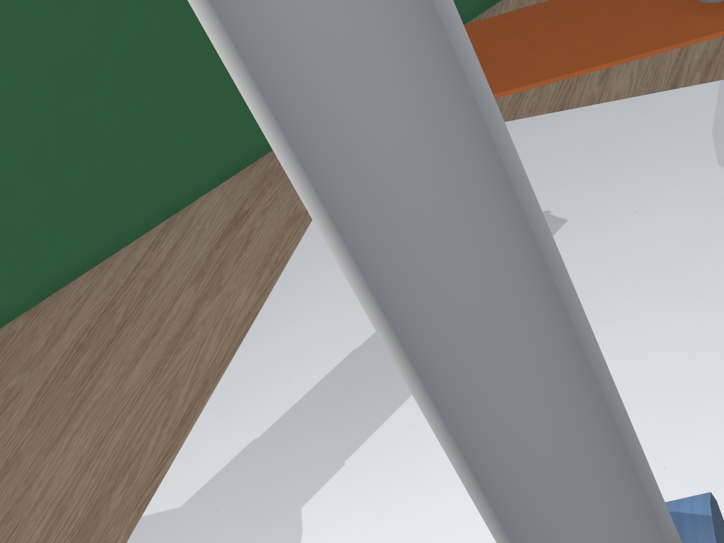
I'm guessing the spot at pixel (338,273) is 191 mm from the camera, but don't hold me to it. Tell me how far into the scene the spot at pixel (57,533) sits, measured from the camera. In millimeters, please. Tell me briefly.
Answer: The spot at pixel (57,533) sits 2723 mm from the camera.
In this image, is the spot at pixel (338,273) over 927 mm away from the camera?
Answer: yes
